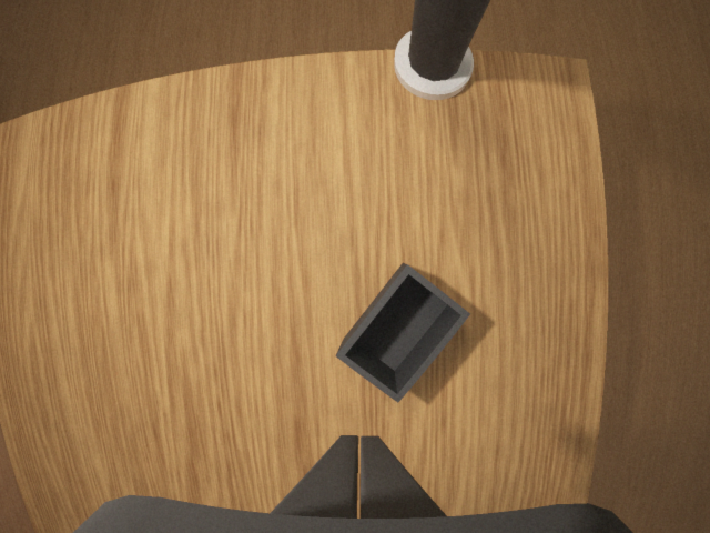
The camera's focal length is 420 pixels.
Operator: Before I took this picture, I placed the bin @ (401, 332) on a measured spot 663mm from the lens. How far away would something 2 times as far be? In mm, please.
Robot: That would be 1326mm.
